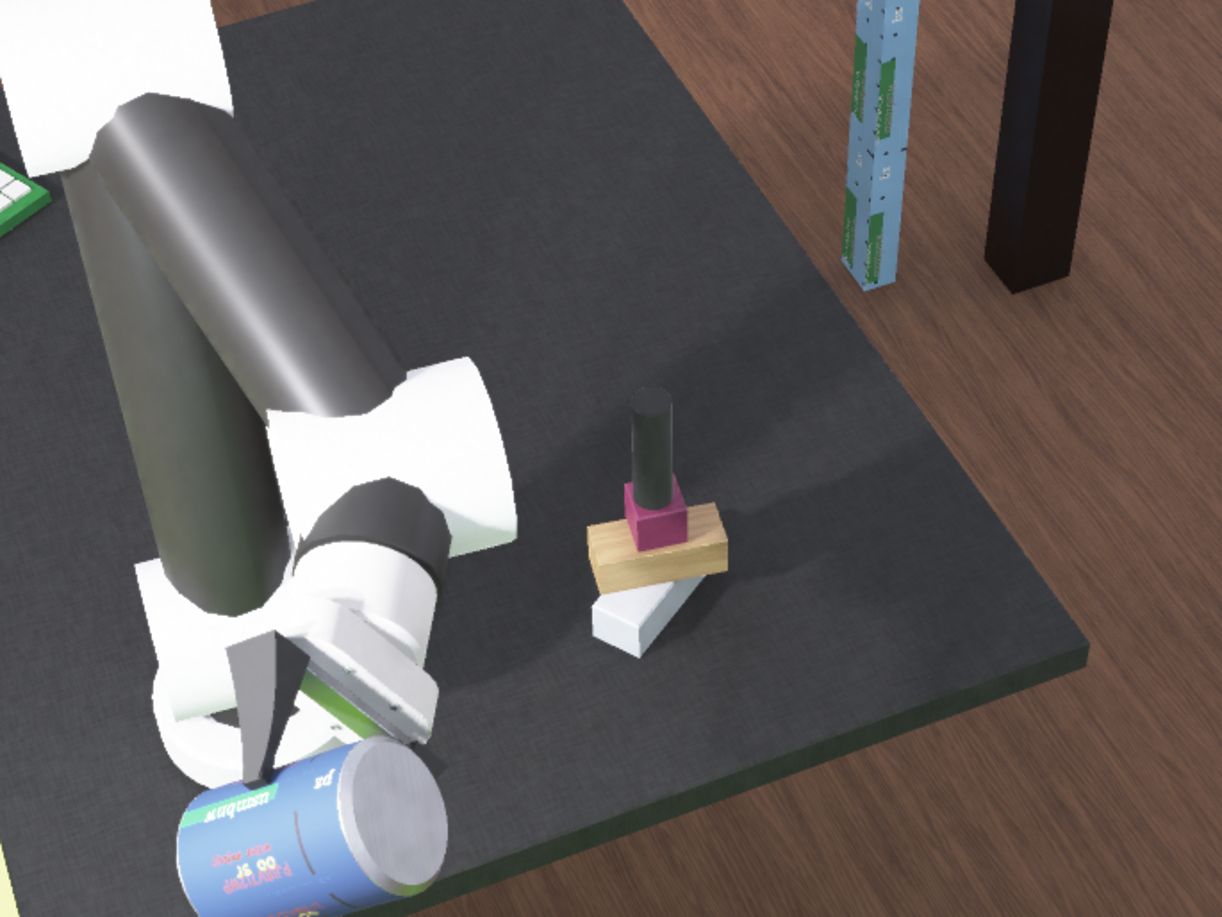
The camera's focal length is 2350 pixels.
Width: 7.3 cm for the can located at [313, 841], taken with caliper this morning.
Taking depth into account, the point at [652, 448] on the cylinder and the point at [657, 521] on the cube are 6.4 cm apart.
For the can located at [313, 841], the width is 7.3 cm.
